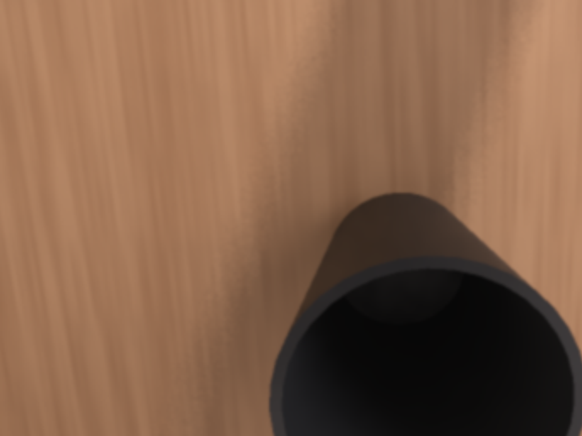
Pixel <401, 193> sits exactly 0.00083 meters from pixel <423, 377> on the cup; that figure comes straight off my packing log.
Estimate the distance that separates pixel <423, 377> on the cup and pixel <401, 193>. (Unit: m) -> That 0.00083 meters doesn't fit this picture. I'd estimate 0.064 meters.
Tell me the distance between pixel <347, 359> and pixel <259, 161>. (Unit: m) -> 0.076 meters
